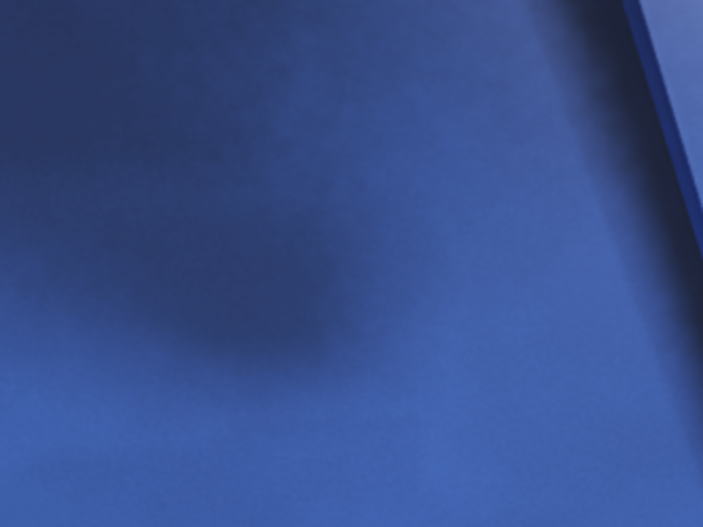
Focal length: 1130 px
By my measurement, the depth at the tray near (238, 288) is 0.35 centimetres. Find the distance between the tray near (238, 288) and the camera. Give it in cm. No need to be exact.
It looks closer to 15 centimetres, so I'd double-check that 0.35 centimetres.
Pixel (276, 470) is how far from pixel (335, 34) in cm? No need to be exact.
7 centimetres.
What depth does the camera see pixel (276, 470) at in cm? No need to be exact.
17 centimetres.
